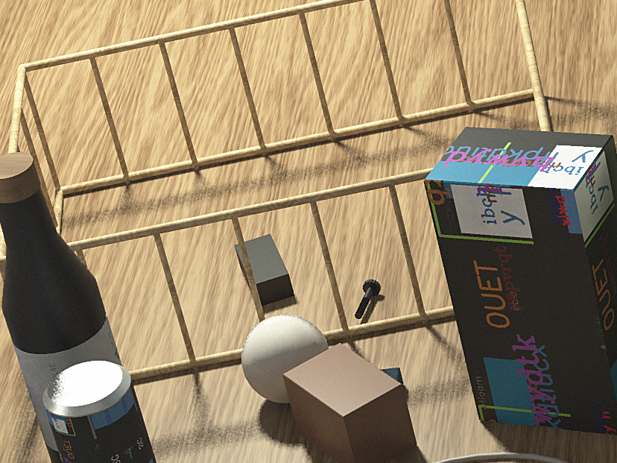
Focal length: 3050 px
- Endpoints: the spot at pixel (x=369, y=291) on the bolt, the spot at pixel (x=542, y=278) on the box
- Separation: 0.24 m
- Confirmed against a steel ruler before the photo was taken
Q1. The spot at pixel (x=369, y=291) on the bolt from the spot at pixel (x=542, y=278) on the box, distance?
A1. 0.24 m

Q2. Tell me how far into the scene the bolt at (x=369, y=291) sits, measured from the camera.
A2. 1.96 m

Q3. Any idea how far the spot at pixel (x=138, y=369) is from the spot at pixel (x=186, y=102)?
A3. 0.36 m

